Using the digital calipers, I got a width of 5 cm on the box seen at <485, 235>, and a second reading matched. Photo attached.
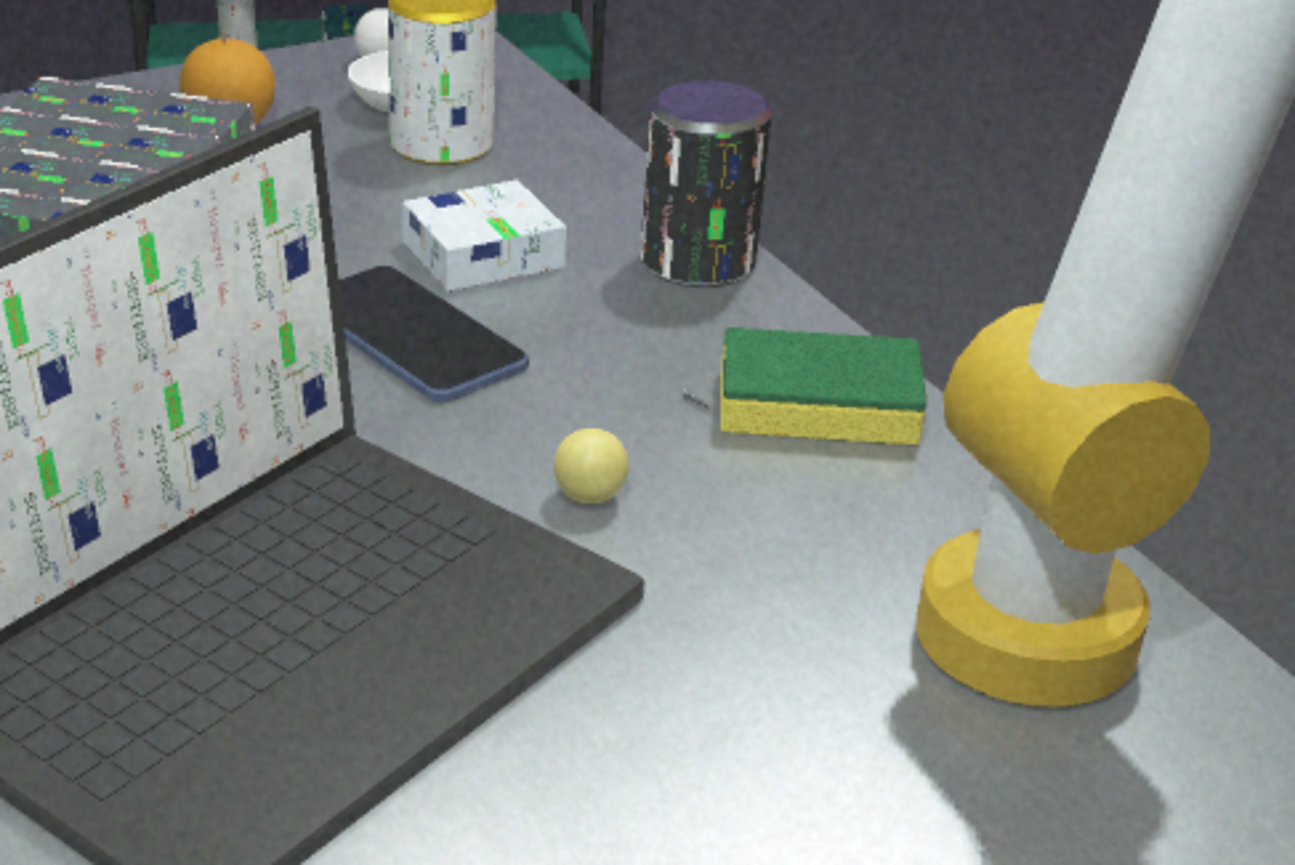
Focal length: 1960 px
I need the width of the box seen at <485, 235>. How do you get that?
True span = 5.0 cm (as stated)
So the width is 5.0 cm.
